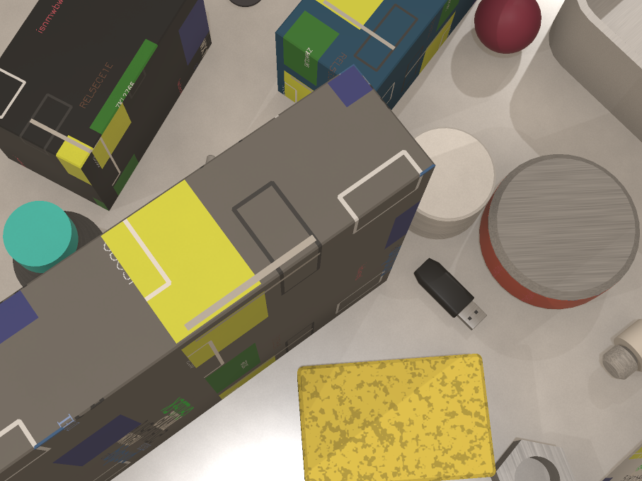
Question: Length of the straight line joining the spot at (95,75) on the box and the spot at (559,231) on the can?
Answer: roughly 10.4 inches

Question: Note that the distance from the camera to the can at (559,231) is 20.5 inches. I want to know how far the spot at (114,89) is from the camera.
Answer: roughly 19.3 inches

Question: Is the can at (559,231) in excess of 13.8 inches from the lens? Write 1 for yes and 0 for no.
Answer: 1

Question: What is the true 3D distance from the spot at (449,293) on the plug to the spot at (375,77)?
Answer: roughly 5.2 inches

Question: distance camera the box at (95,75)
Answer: roughly 19.4 inches

